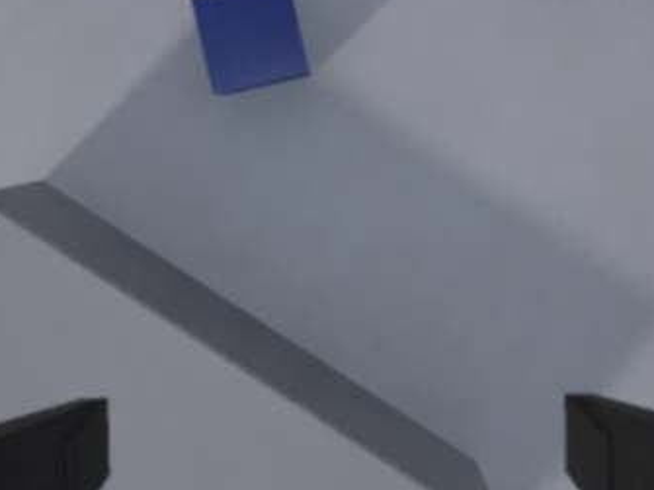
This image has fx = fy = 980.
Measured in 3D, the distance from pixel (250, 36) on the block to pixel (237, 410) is 9.1 centimetres.
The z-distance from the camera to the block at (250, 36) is 23.9 centimetres.
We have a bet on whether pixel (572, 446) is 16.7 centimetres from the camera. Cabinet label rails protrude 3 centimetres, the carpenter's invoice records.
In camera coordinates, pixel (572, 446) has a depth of 16.4 centimetres.
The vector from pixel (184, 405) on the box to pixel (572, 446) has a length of 9.3 centimetres.
